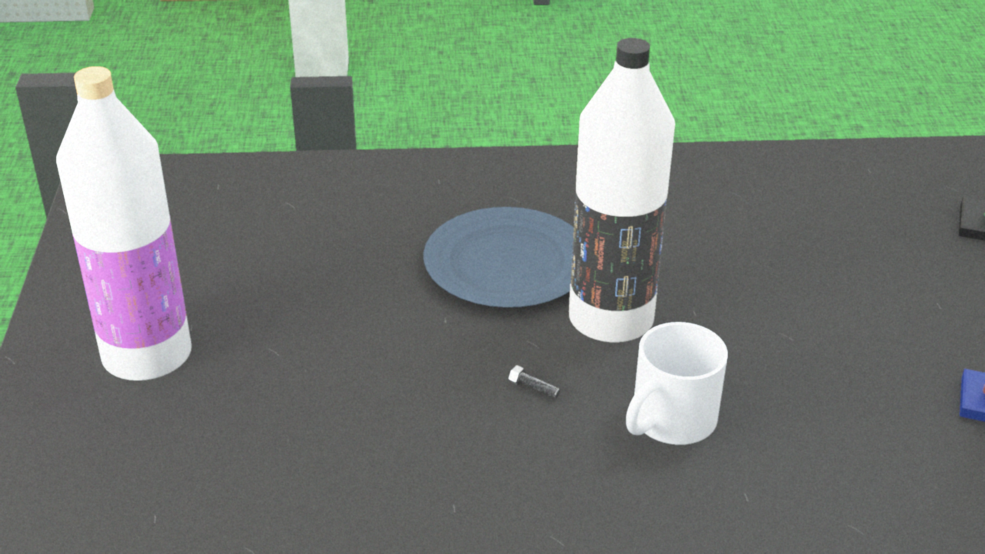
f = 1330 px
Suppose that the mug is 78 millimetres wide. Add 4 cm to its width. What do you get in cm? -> 11.8 cm
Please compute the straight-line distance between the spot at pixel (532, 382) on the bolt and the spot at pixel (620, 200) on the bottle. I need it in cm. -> Roughly 19.6 cm
